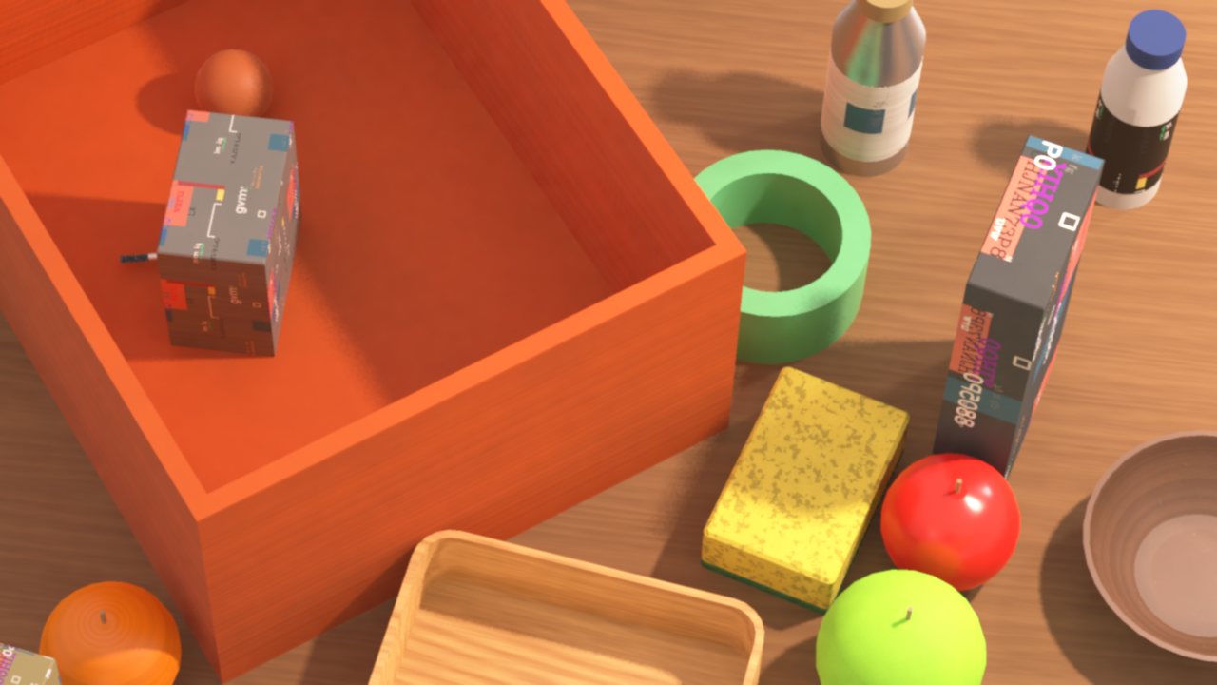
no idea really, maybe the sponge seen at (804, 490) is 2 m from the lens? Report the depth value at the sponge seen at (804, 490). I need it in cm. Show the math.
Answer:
Actual size: about 11.6 cm
Opposite edges: (758, 589), (849, 390)
Size in the image = sqrt((849 - 758)^2 + (589 - 390)^2) = 219 px
Focal length: about 3540 px
Depth = focal length * actual size / size in the image = 3540 * 11.6 / 219 = 187.5 cm
